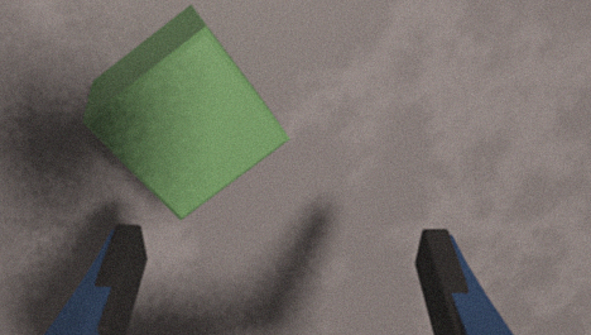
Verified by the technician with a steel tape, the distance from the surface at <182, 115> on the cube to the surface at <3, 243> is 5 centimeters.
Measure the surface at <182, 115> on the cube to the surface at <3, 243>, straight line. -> Based on your figure, 5 centimeters.
